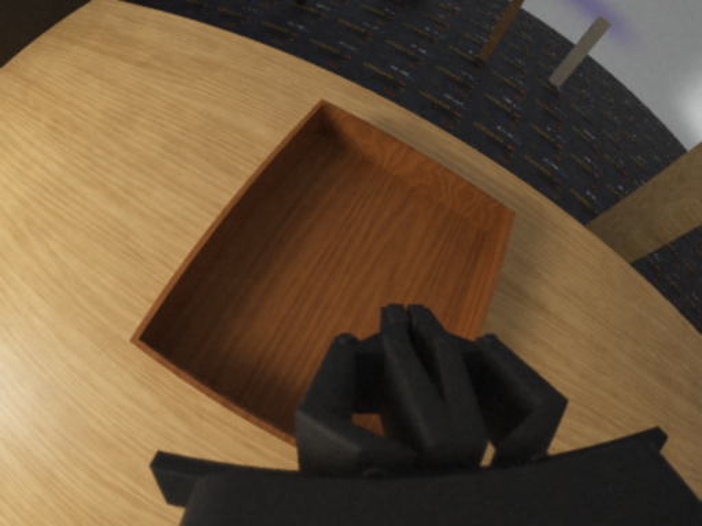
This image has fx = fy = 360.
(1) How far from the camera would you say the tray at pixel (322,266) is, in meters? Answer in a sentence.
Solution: That's 0.327 m.
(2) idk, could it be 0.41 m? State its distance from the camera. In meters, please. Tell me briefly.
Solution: Around 0.327 m.
